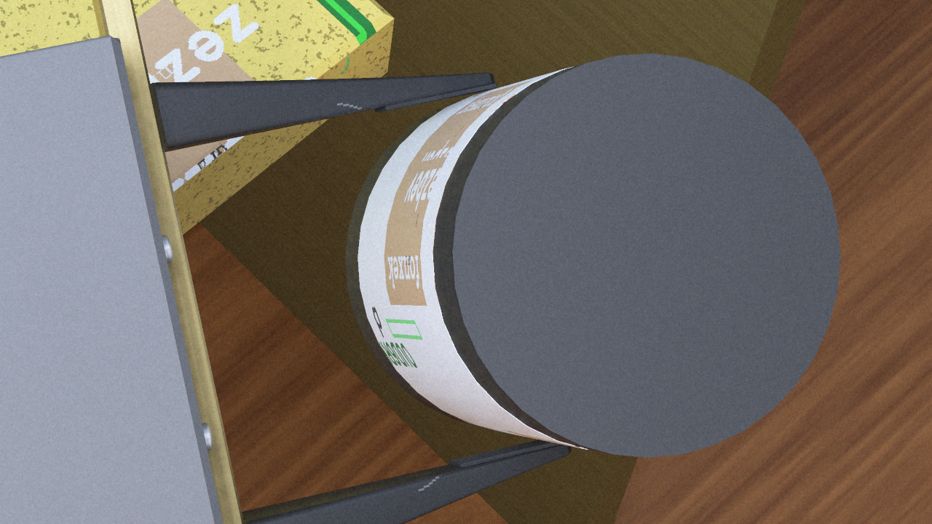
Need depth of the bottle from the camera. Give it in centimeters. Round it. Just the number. 47
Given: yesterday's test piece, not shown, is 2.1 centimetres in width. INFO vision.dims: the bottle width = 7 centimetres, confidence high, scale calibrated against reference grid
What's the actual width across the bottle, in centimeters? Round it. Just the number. 7
